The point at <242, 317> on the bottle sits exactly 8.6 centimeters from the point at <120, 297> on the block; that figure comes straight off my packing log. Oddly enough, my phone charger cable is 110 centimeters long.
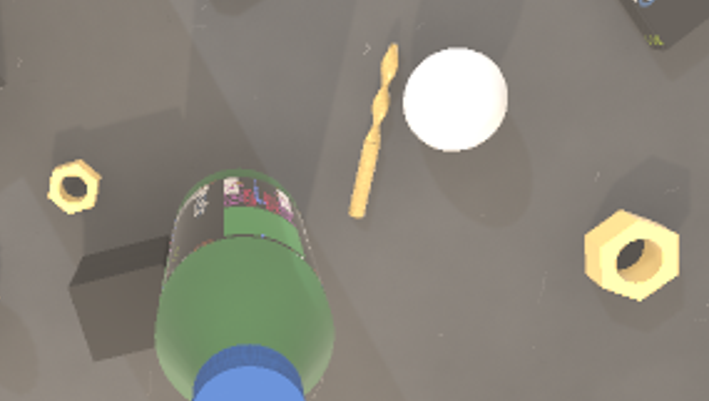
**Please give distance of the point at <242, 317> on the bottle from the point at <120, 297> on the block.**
8.6 centimeters

